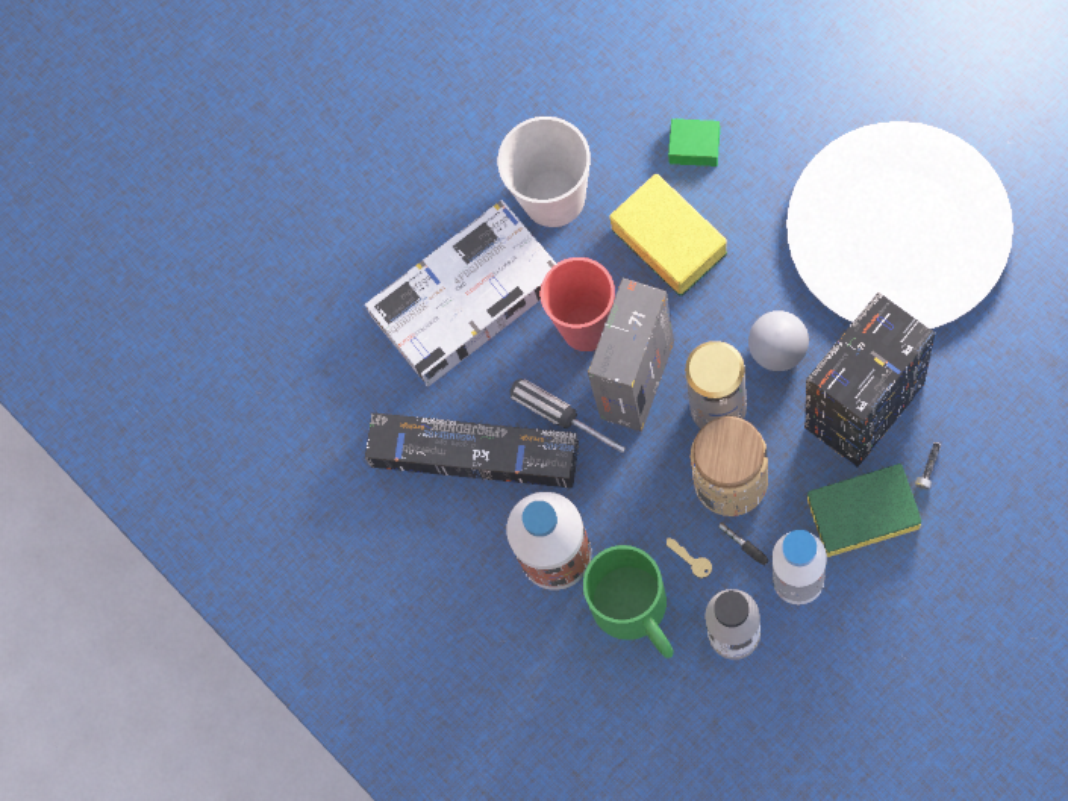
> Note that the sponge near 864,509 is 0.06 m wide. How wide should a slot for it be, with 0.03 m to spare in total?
0.09 m.
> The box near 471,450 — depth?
2.05 m.
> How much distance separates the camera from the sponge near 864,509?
2.02 m.
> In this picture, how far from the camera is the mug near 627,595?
2.03 m.
